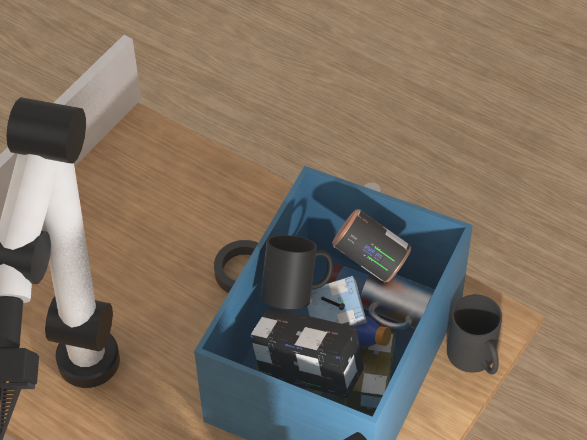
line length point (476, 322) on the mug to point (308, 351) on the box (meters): 0.36
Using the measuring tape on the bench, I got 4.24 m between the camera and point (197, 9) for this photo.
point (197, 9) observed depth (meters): 4.24
